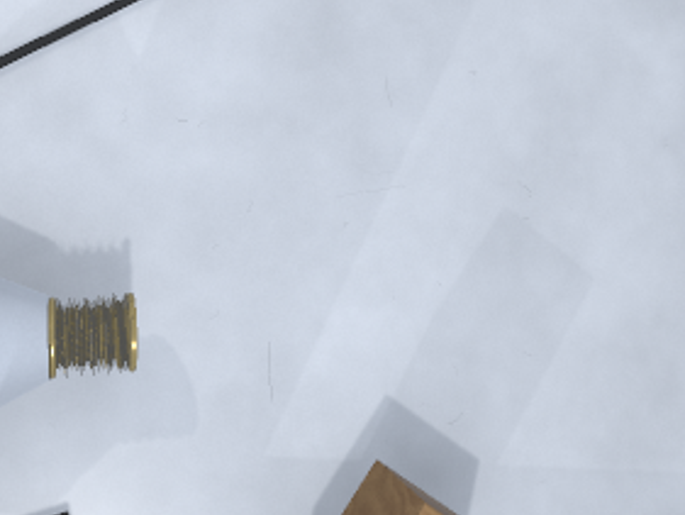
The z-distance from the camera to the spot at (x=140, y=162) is 11.6in.
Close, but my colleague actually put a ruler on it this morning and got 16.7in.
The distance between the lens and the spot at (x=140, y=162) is 16.7in.
